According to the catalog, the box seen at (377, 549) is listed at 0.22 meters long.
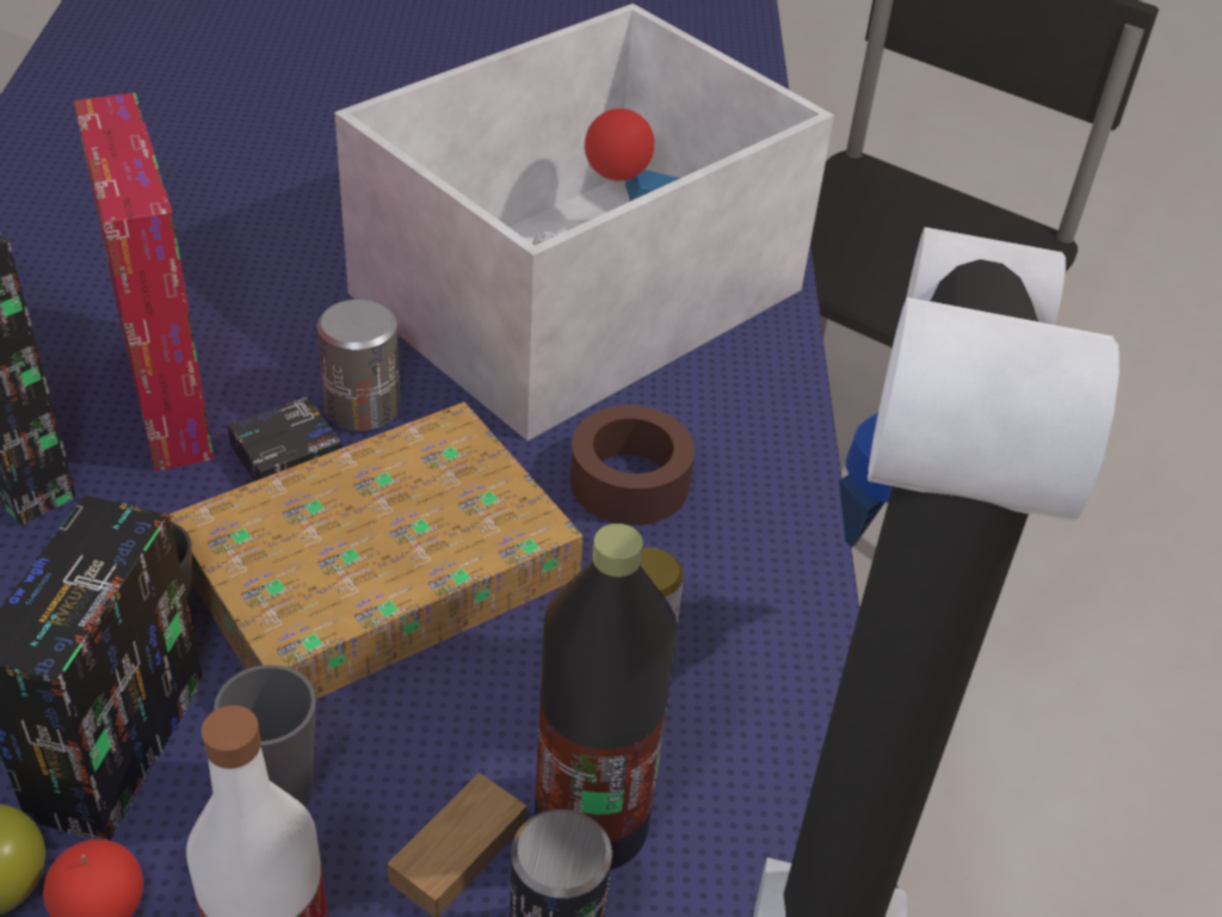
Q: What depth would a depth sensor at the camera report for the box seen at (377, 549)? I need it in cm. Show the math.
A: Real size = 22.0 cm (as stated)
Edges: (215, 619), (528, 475)
Size in the image = sqrt((528 - 215)**2 + (619 - 475)**2) = 345 px
Focal length ~ 1460 px
Depth = focal length * real size / size in the image = 1460 * 22.0 / 345 = 93.1 cm
